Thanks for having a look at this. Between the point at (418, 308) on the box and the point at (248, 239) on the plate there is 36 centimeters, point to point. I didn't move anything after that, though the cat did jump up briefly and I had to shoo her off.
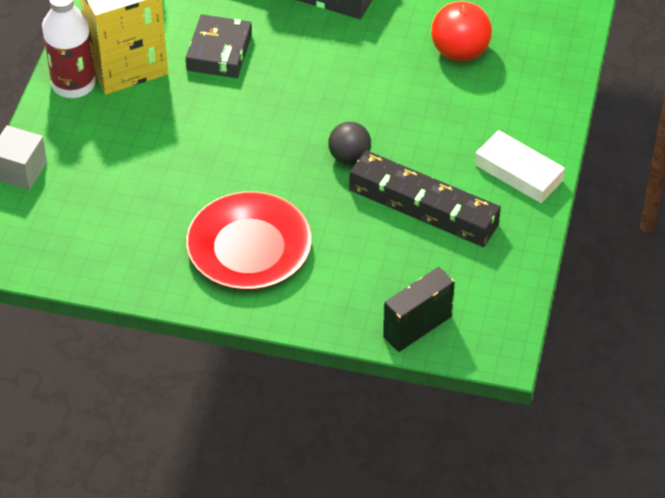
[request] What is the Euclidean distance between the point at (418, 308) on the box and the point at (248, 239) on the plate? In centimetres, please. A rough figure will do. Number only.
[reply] 36
